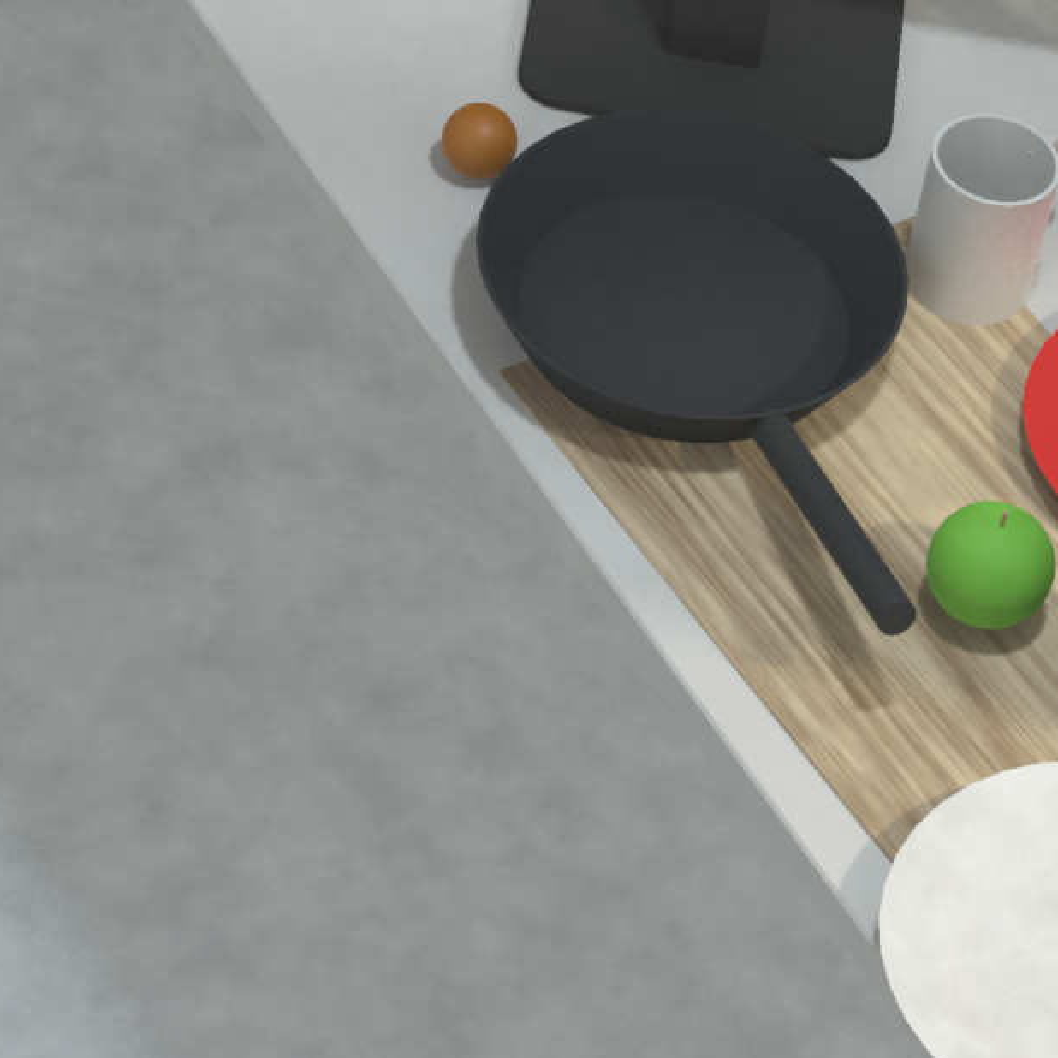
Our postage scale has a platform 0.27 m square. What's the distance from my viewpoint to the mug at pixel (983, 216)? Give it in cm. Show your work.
Actual span ≈ 11.8 cm
Endpoints: (950, 320), (1010, 118)
Span in pixels = sqrt((1010 - 950)^2 + (320 - 118)^2) = 211 px
Focal length ≈ 4490 px
Depth = focal length * actual span / span in pixels = 4490 * 11.8 / 211 = 251.1 cm
